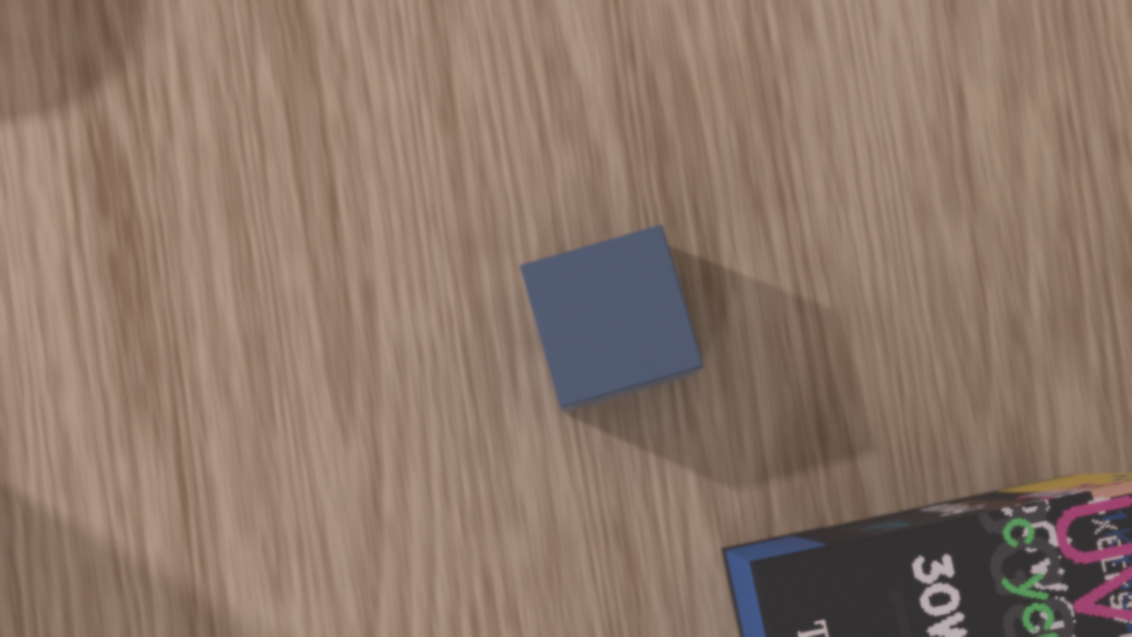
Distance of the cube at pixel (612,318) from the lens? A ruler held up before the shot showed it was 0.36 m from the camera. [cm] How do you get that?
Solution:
Distance from the camera ≈ 36.0 cm (given)
No estimate is needed, so the answer is 36.0 cm.
